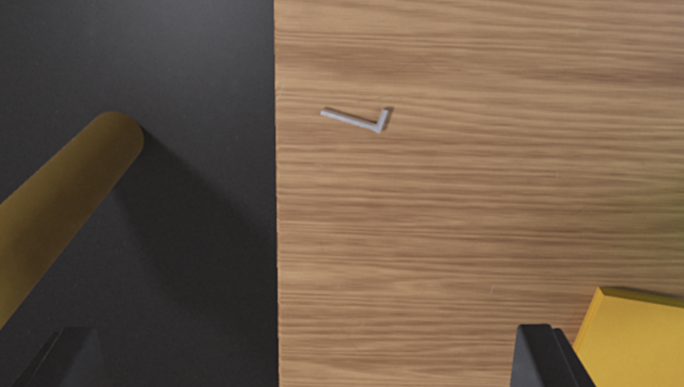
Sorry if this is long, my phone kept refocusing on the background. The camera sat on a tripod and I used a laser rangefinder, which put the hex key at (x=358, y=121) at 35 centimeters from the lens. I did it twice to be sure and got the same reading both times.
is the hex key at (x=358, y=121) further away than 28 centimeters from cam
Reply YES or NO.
YES.
